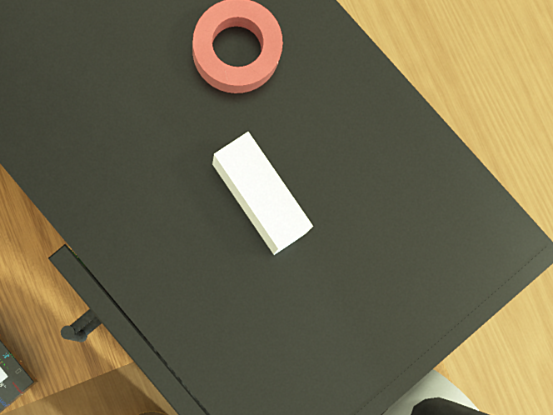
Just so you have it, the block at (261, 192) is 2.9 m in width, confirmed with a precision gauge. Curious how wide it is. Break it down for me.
2.9 m can't be right, so I'll go by the picture.
Depth ≈ 63.9 cm
Endpoints: (241, 206), (280, 179)
Size in pixels = √((280 − 241)² + (206 − 179)²) = 47 px
Focal length ≈ 1070 px
Actual size = depth × size in pixels ÷ focal length = 63.9 × 47 ÷ 1070 = 2.8 cm
